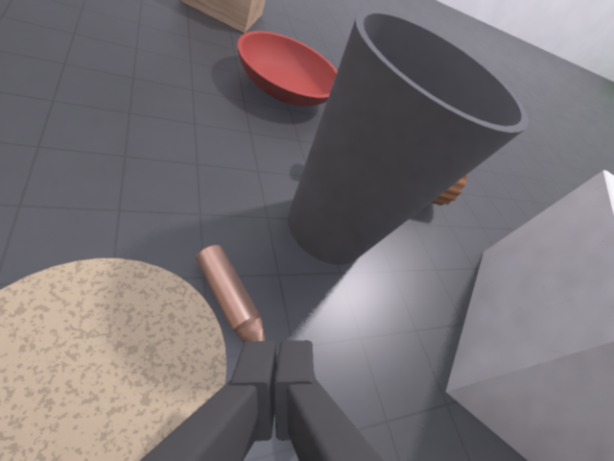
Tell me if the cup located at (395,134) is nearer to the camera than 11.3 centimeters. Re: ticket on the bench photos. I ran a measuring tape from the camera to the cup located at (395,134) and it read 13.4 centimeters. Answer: No.
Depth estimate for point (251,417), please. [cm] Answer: Around 10.5 centimeters.
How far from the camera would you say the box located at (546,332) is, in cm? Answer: Around 16.2 centimeters.
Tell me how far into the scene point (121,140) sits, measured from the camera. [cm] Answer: Around 22 centimeters.
